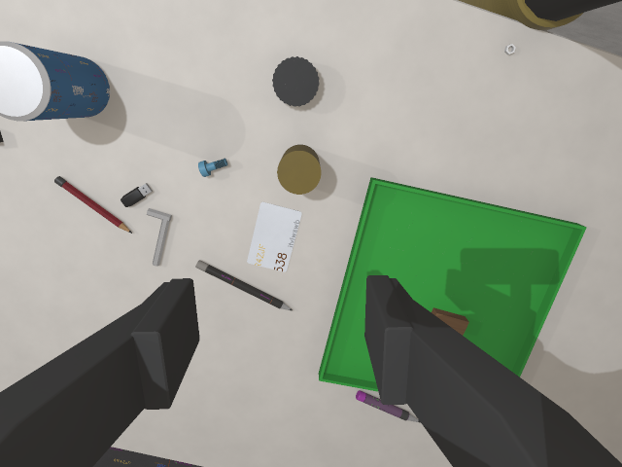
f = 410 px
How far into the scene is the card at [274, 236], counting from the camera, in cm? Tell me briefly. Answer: It's roughly 52.6 cm from the lens.
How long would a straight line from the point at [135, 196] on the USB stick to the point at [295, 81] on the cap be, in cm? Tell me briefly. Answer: Just about 23.9 cm.
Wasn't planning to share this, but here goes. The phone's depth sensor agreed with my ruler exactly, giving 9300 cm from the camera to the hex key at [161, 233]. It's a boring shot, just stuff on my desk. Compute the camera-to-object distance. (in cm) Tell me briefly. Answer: About 51.6 cm, going by the photo. Is 9300 cm a typo?
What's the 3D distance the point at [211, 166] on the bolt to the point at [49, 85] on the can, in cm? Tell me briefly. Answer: Estimated: 17.7 cm.
